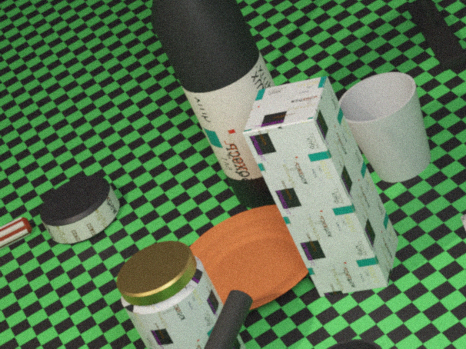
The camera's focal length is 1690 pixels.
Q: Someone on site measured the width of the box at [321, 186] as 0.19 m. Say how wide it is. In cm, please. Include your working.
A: Real span = 19.0 cm (your figure)
There's nothing to calculate: the width is 19.0 cm.
